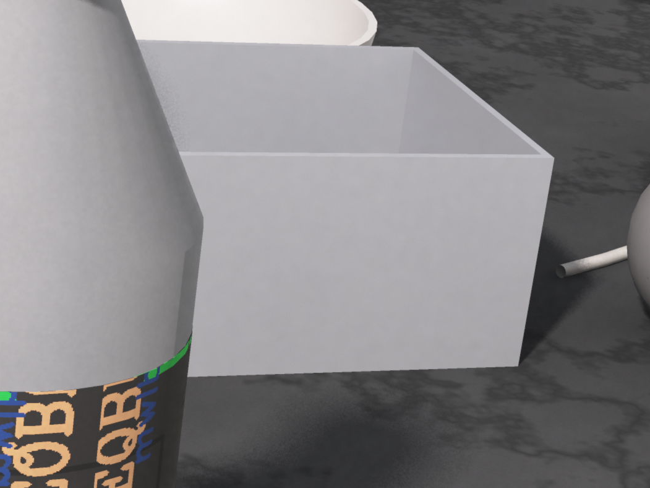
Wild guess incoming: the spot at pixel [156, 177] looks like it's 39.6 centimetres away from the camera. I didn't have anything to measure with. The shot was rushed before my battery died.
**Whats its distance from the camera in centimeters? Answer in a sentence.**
Seen from the camera, the spot at pixel [156, 177] lies at a depth of 29.7 centimetres.

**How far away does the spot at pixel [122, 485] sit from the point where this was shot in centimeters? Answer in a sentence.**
The depth of the spot at pixel [122, 485] is 30.5 centimetres.

